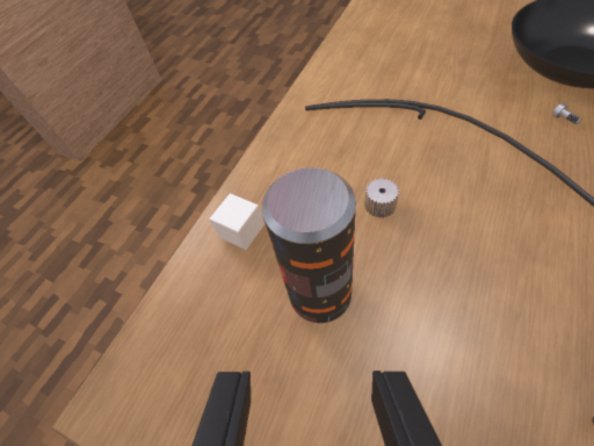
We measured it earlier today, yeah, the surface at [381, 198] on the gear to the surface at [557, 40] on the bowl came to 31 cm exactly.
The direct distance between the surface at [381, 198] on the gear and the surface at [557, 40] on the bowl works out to 31 cm.
